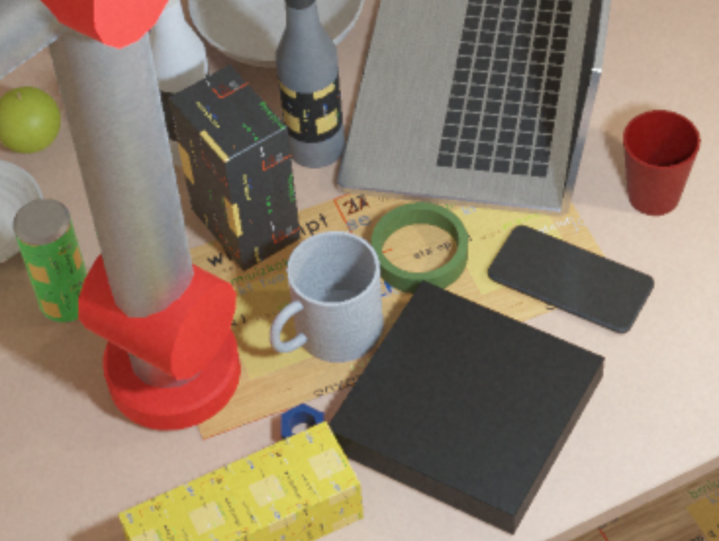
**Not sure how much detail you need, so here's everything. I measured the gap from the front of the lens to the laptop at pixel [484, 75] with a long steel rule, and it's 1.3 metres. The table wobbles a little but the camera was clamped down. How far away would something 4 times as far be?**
5.2 metres

